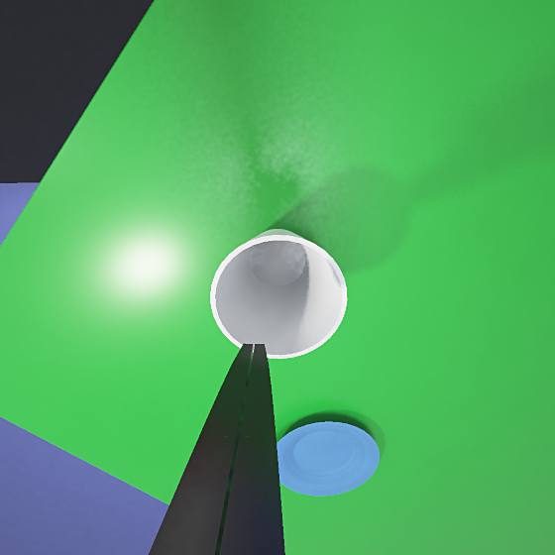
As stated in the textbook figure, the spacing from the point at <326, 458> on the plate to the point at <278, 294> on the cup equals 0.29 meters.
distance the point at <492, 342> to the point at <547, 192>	0.18 meters
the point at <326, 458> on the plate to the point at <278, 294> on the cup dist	0.29 meters
